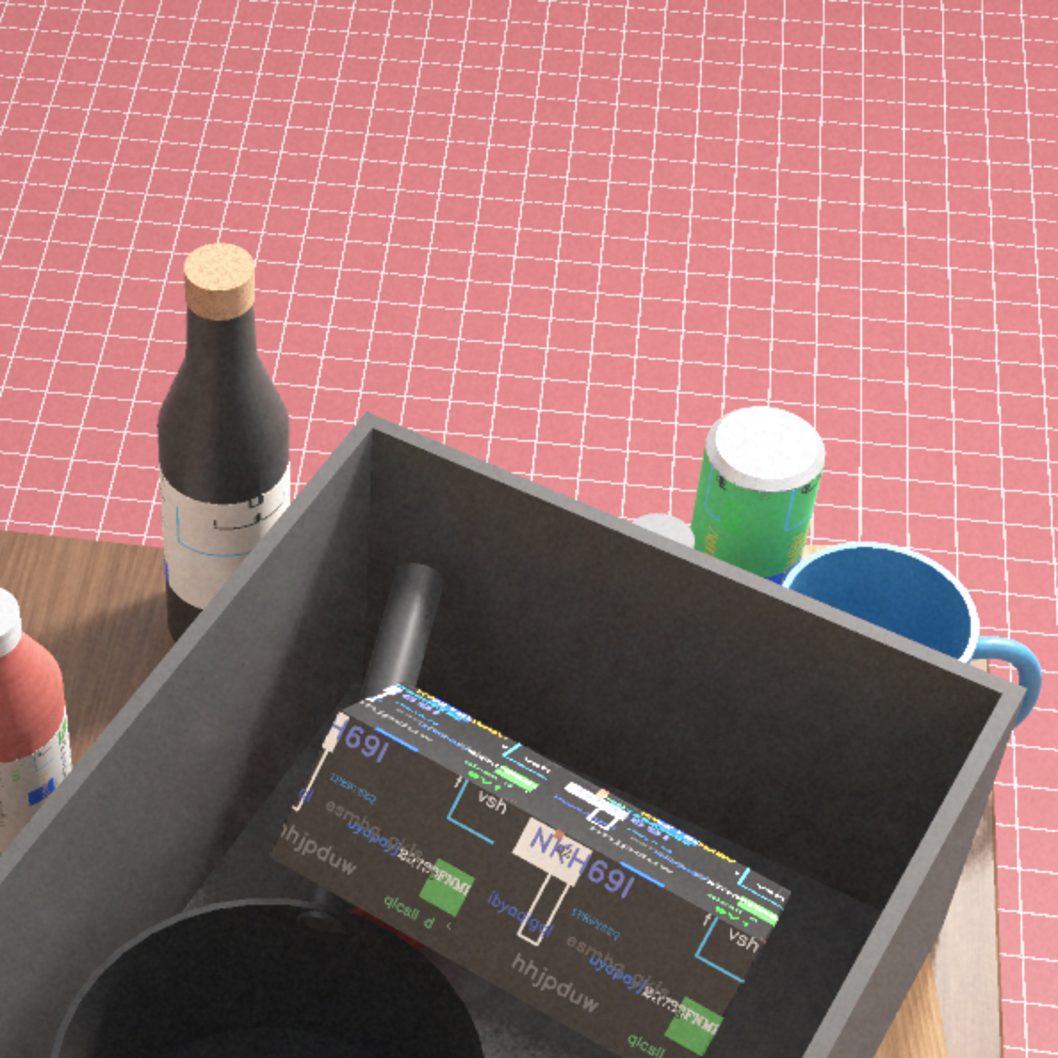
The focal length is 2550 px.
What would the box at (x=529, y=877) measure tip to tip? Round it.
17 centimeters
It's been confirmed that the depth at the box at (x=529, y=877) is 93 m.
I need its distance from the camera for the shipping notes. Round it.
About 93 centimeters, going by the photo. Is 93 m a typo?
